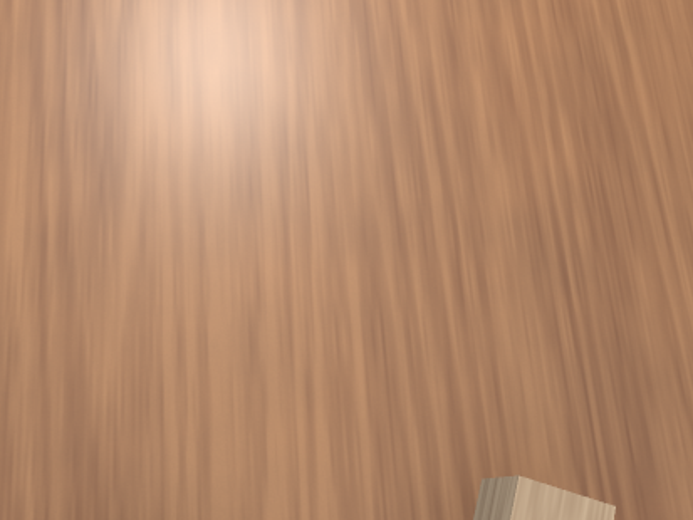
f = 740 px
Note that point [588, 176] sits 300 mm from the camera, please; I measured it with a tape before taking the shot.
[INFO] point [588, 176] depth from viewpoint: 300 mm
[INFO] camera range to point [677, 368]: 281 mm
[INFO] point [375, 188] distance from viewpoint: 281 mm
